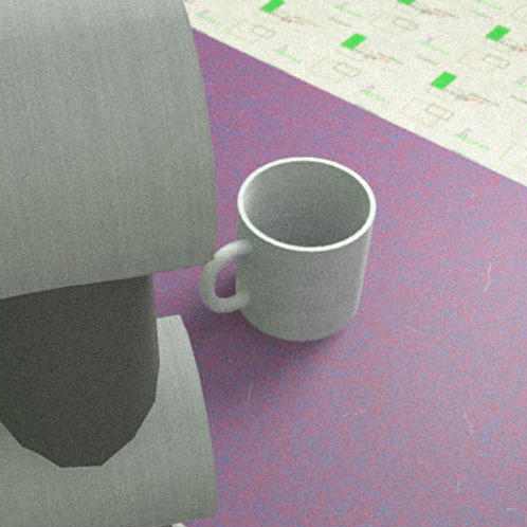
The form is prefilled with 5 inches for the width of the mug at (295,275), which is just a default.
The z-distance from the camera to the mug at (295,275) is 23.6 inches.
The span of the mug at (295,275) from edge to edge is 3.7 inches.
